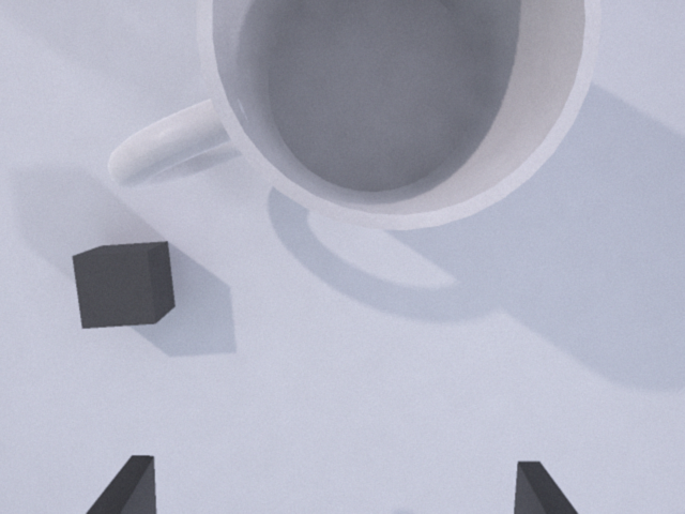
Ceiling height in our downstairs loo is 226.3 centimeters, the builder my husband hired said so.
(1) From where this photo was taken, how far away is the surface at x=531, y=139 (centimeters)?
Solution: It's roughly 12.6 centimeters from the lens.
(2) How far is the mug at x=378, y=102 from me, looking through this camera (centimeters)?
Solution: That's 20.6 centimeters.
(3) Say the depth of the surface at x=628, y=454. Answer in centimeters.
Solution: I'd say 23 centimeters.
